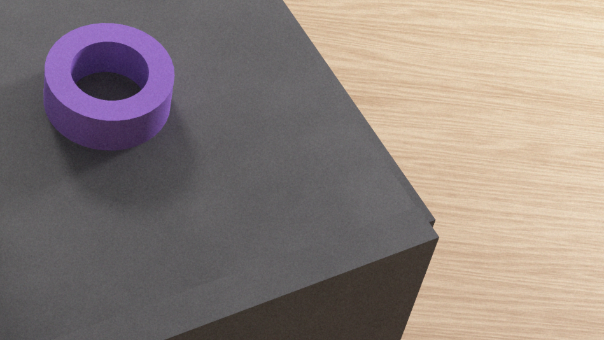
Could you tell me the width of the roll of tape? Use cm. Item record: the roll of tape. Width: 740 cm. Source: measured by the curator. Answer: Roughly 5.2 cm. The 740 cm figure must have the wrong number or unit.
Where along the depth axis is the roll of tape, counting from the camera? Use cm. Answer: 63.8 cm
